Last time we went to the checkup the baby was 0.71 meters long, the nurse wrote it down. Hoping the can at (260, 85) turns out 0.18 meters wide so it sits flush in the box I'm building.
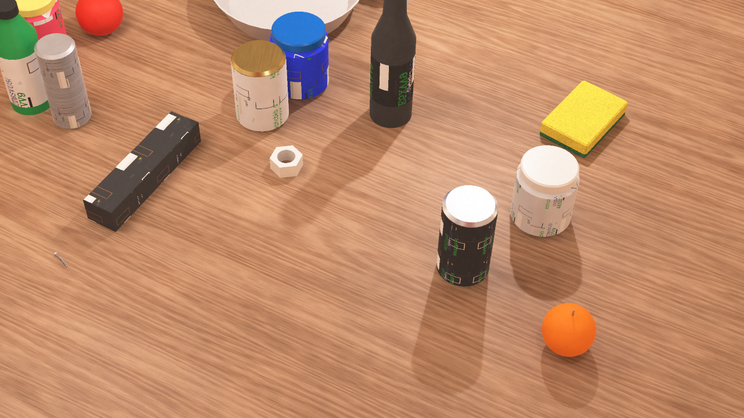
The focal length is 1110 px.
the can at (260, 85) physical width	0.07 meters.
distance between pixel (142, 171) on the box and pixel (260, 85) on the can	0.19 meters.
